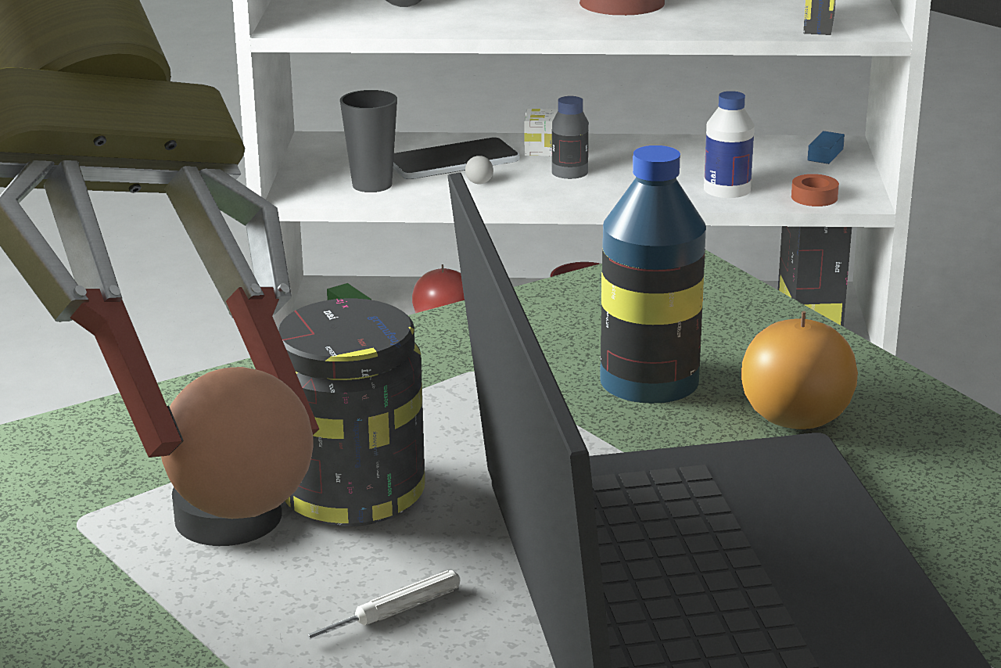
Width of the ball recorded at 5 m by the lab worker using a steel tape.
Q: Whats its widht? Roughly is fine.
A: That 5 m doesn't fit this picture. I'd estimate 5 centimetres.
